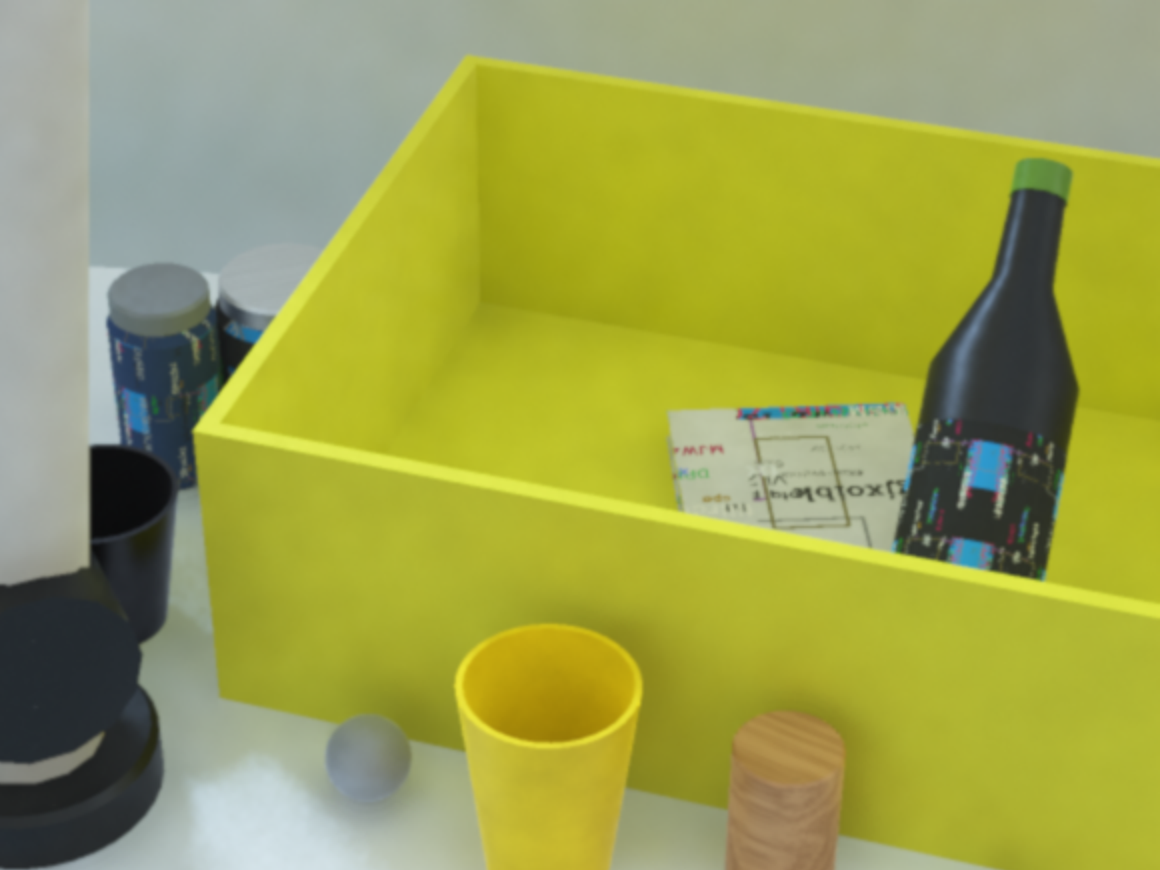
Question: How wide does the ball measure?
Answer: 0.041 meters.

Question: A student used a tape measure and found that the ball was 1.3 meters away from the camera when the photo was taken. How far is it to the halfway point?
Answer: 0.65 meters.

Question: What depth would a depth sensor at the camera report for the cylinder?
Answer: 1.225 meters.

